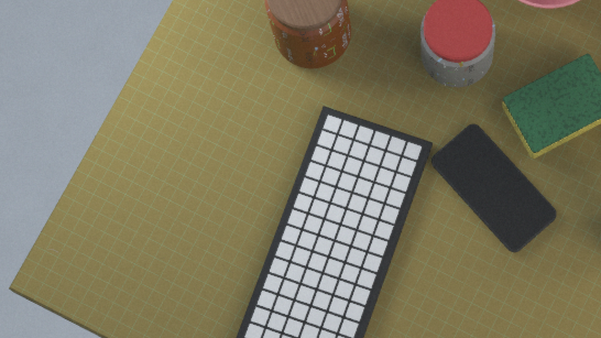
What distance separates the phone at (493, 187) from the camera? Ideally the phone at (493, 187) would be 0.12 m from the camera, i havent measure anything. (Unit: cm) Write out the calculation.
Real span ≈ 6.7 cm
Edge pixels: (471, 207), (515, 168)
Apparent span = √((515 − 471)² + (207 − 168)²) = 59 px
Focal length ≈ 1850 px
Depth = focal length × real span / apparent span = 1850 × 6.7 / 59 = 210.1 cm
